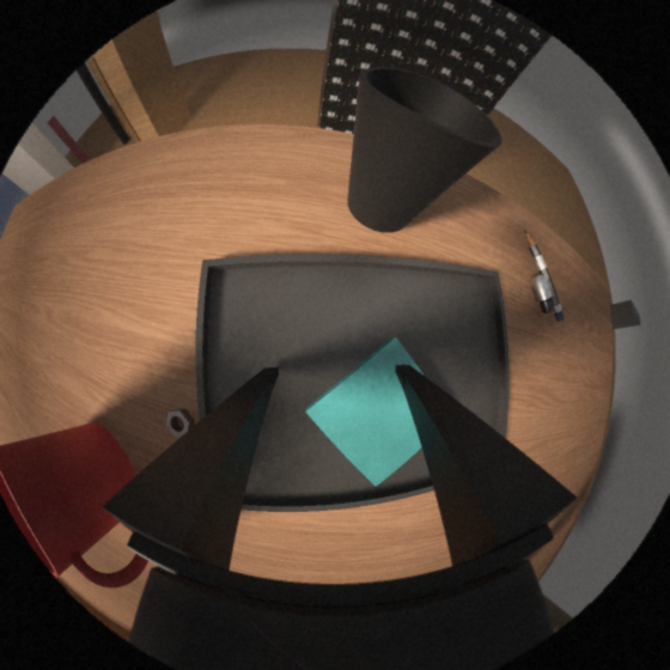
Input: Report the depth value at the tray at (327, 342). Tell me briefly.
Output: The distance from the camera to the tray at (327, 342) is 13.2 centimeters.
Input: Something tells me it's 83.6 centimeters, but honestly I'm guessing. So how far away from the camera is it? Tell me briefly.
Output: The distance from the camera to the tray at (327, 342) is 13.2 centimeters.
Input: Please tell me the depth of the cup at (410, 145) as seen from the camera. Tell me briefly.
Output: The cup at (410, 145) is at a depth of 6.5 centimeters.
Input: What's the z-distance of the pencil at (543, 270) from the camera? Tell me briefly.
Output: The range from the camera to the pencil at (543, 270) is 16.3 centimeters.
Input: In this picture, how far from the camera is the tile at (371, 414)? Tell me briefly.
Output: The camera is separated from the tile at (371, 414) by 12.1 centimeters.
